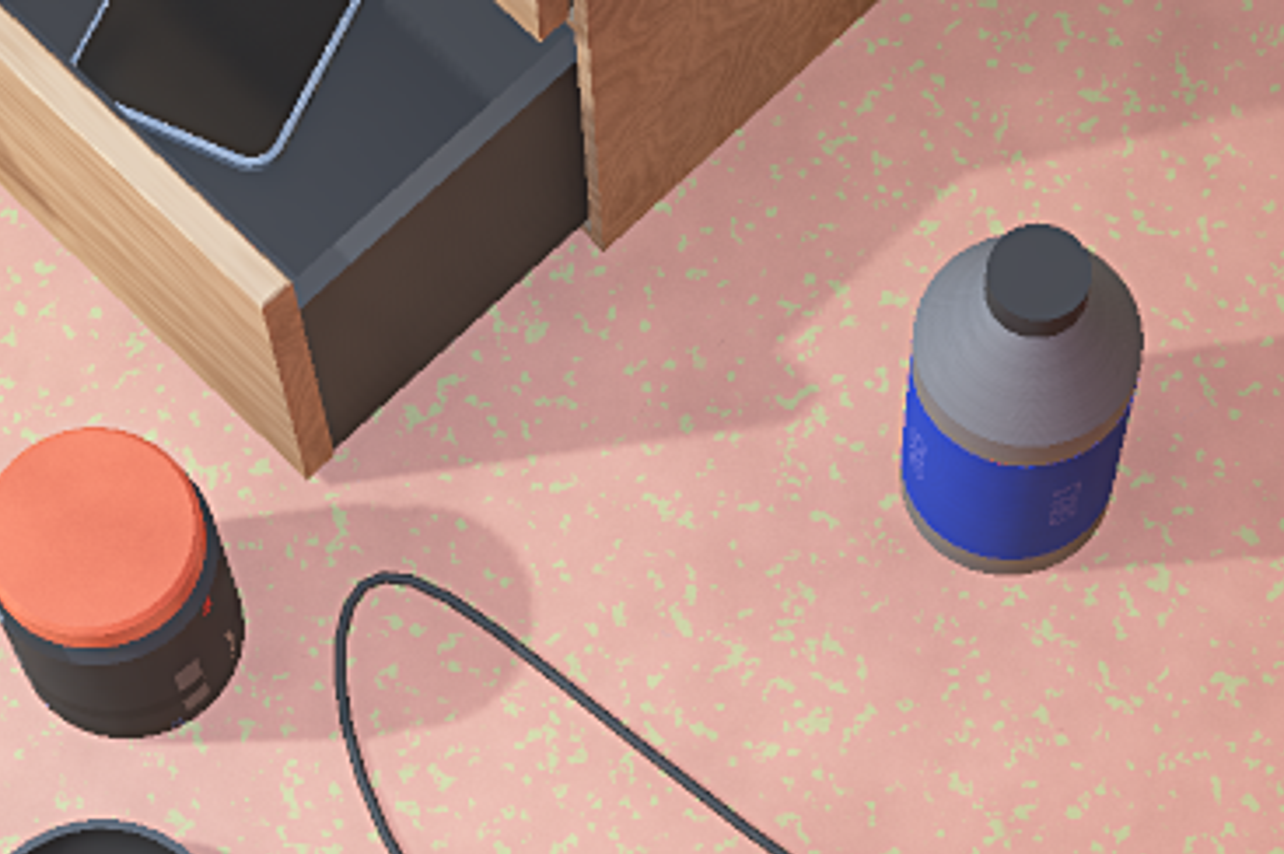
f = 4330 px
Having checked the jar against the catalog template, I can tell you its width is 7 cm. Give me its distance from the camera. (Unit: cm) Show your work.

Real size = 7.0 cm (as stated)
Edges: (6, 635), (216, 530)
Size in pixels = √((216 - 6)² + (635 - 530)²) = 235 px
Distance from the camera = focal length · real size / size in pixels = 4330 · 7.0 / 235 = 129.0 cm
